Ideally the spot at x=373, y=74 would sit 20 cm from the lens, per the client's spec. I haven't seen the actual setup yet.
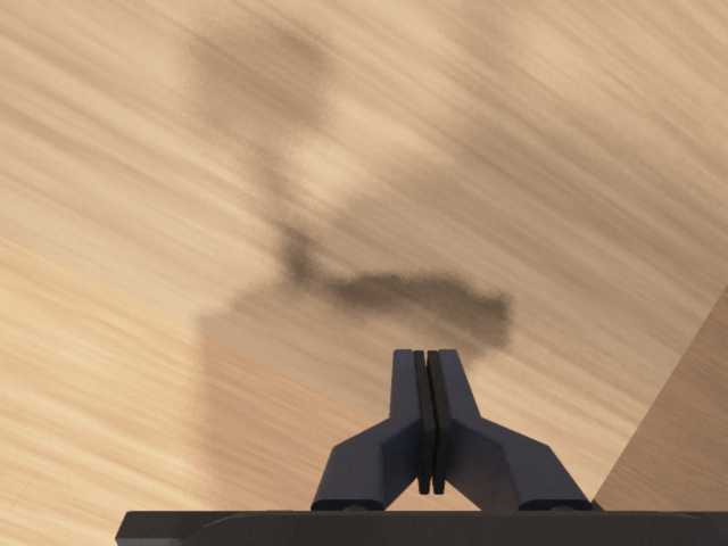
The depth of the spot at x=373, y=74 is 18 cm.
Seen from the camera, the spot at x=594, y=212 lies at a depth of 20 cm.
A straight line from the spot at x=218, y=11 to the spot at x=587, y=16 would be 14 cm long.
